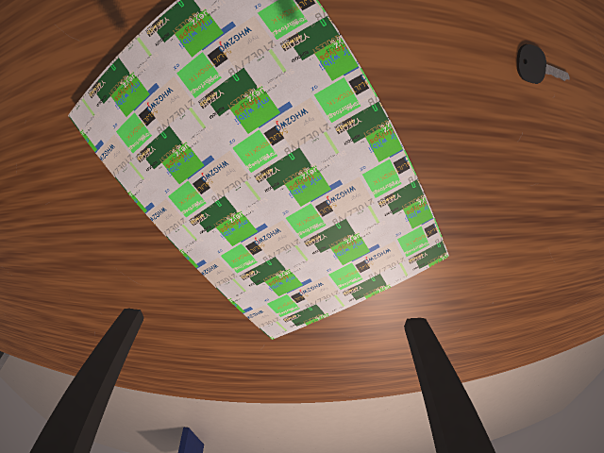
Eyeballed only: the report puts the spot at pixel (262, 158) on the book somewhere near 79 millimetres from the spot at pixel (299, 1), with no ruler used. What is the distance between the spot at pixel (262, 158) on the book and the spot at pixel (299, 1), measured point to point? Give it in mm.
roughly 93 millimetres
